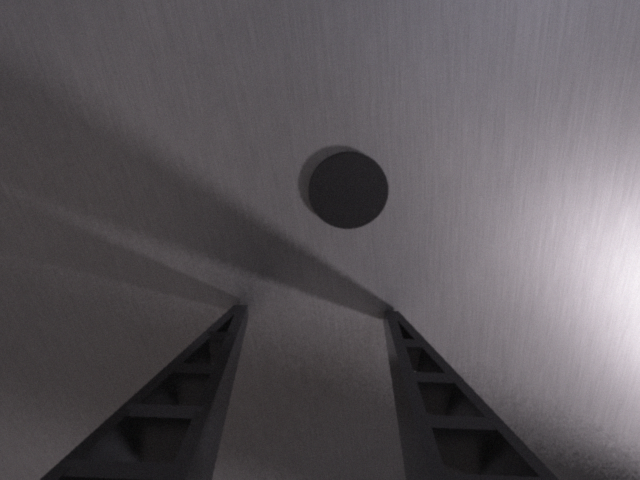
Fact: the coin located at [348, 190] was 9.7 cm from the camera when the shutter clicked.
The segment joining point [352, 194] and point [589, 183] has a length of 5.8 cm.
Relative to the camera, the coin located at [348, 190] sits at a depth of 9.7 cm.
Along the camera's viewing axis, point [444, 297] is 11.2 cm out.
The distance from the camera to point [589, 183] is 9.6 cm.
